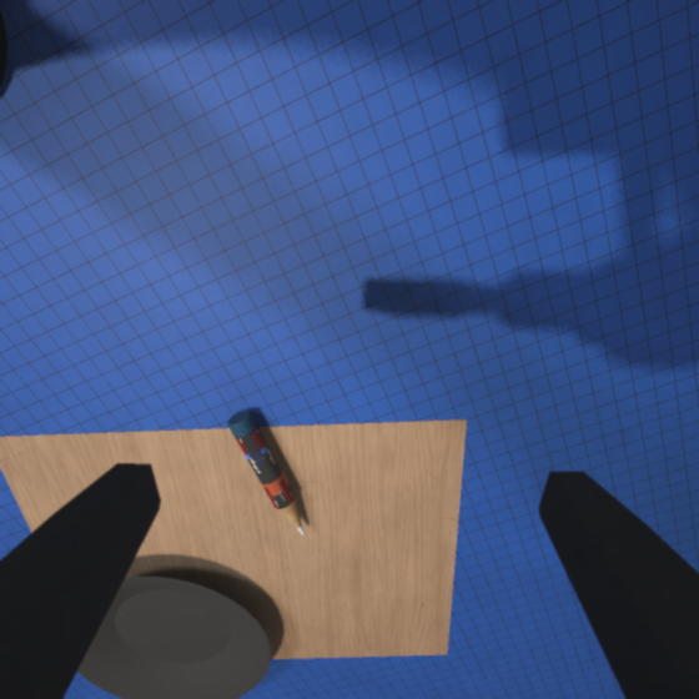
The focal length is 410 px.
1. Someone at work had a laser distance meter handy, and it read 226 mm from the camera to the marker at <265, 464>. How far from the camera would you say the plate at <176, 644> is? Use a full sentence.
The distance between the lens and the plate at <176, 644> is 305 mm.
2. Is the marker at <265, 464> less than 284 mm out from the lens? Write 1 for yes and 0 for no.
1
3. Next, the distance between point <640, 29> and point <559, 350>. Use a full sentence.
Taking depth into account, point <640, 29> and point <559, 350> are 135 mm apart.
